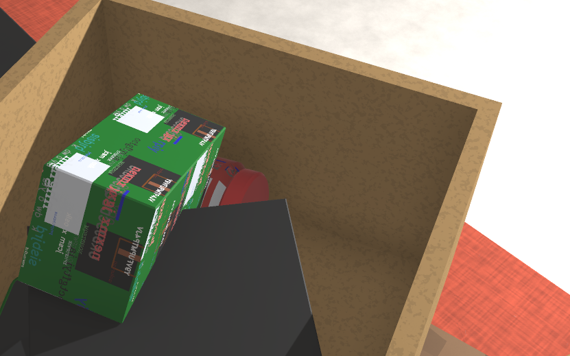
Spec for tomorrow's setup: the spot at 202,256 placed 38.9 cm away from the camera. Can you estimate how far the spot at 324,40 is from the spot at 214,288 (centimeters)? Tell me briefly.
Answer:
154.9 cm or so.
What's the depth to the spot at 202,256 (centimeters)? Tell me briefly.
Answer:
I'd say 48.5 cm.
